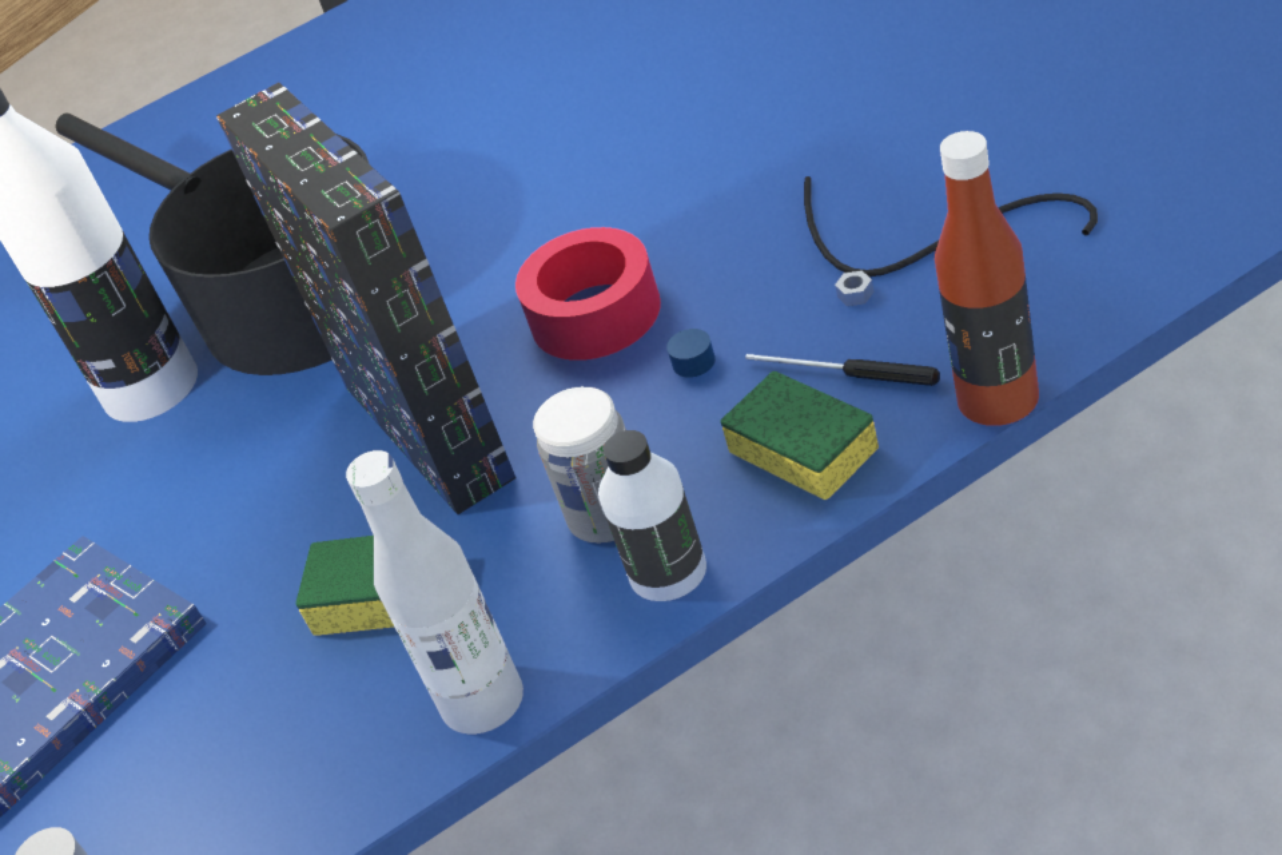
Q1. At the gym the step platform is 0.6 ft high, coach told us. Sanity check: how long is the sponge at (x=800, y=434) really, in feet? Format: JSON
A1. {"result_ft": 0.3}

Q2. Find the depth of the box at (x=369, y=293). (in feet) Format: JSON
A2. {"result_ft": 4}

